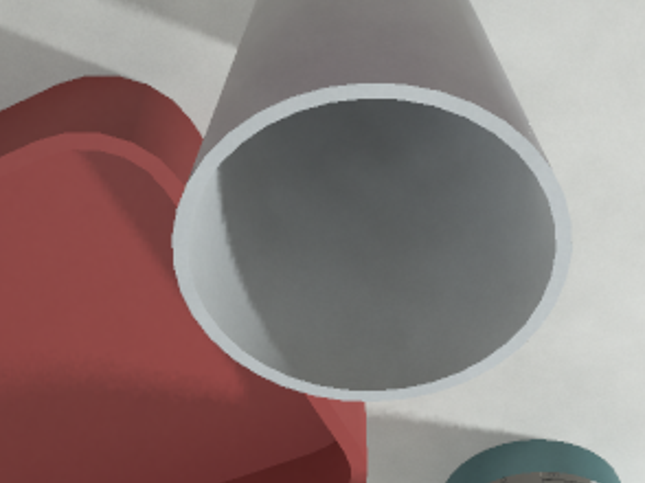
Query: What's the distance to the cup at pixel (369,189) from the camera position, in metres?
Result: approximately 0.288m
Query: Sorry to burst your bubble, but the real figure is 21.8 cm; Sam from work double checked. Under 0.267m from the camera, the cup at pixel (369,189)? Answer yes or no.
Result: yes
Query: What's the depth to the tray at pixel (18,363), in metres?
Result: approximately 0.293m
